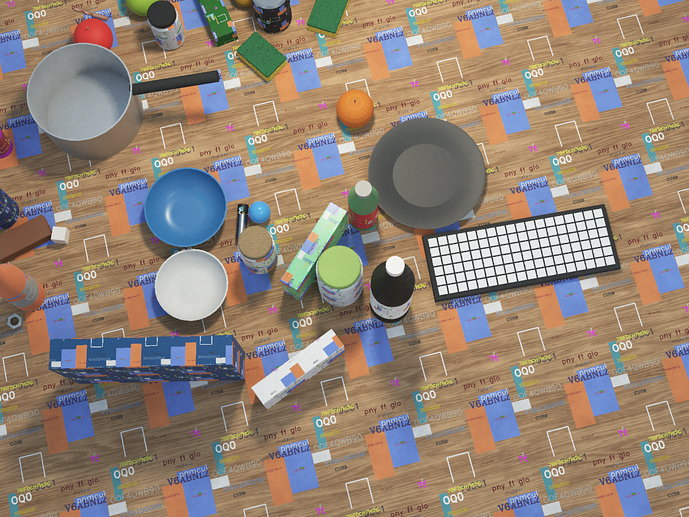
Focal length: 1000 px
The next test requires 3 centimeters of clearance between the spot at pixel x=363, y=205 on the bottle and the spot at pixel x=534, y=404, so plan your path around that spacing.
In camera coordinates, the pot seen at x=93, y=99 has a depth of 201 centimeters.
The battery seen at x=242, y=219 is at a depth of 193 centimeters.
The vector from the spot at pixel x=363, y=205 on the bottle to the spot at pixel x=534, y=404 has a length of 48 centimeters.
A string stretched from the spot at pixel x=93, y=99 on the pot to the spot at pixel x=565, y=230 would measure 97 centimeters.
